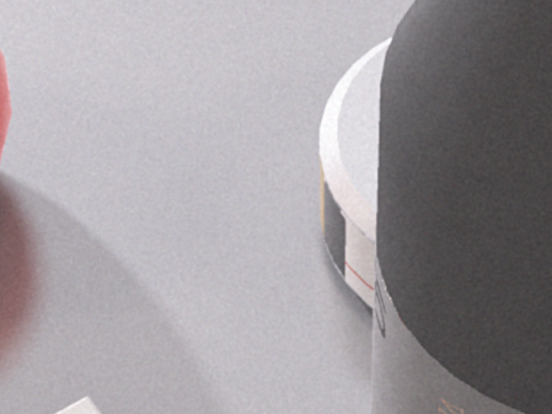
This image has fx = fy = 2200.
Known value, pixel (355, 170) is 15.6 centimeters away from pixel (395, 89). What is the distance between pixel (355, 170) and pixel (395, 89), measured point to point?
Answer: It comes to 15.6 centimeters.
